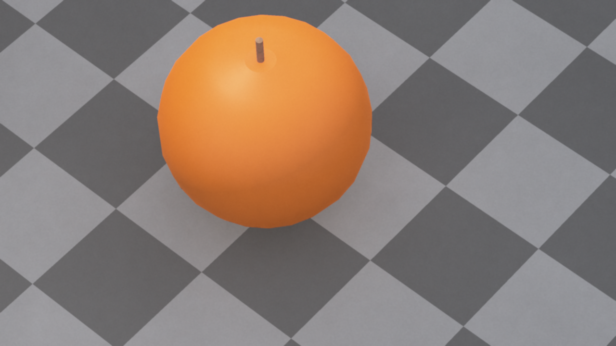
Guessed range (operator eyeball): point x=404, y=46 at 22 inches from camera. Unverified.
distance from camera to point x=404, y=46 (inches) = 30.8
